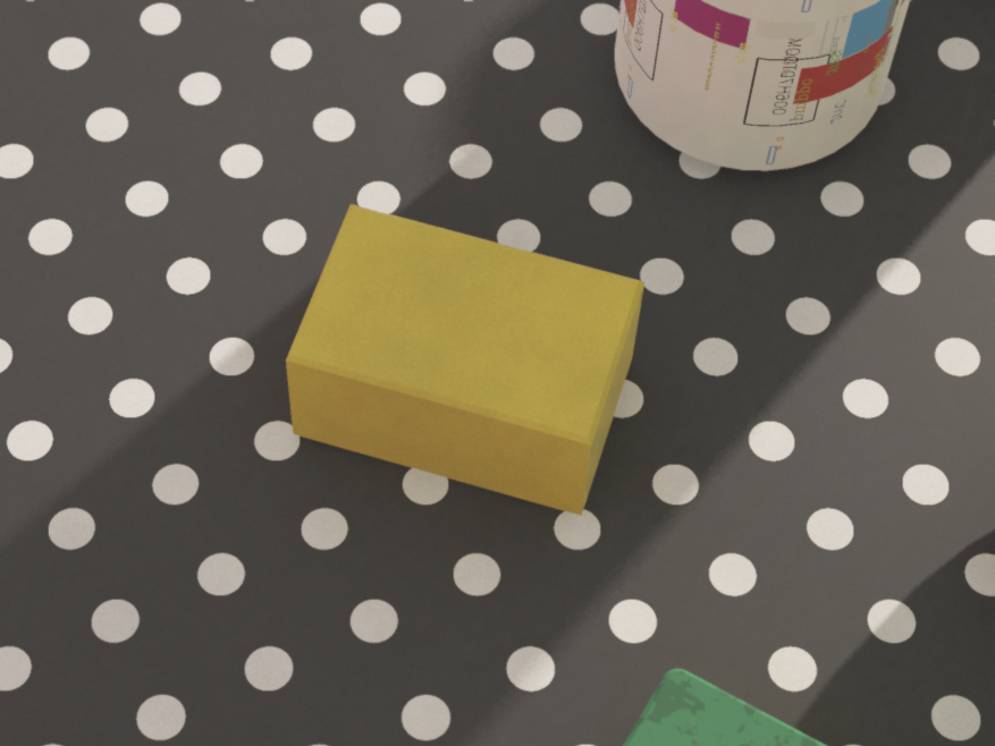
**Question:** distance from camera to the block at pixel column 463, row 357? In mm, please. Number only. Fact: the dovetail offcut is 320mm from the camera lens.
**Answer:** 458

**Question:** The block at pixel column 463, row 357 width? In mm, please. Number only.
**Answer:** 69

